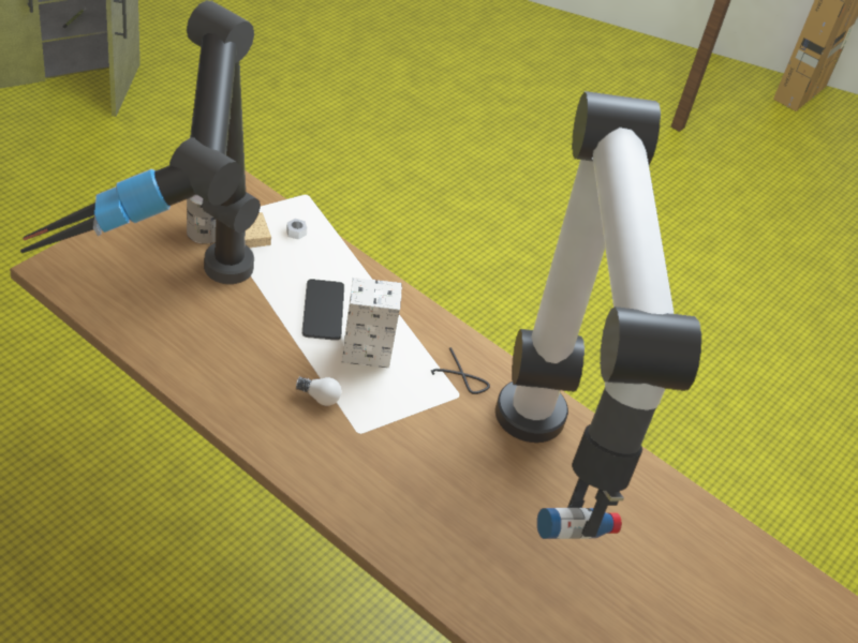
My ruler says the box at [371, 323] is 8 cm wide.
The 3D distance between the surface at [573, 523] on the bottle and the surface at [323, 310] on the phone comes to 72 cm.
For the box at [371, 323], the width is 8 cm.
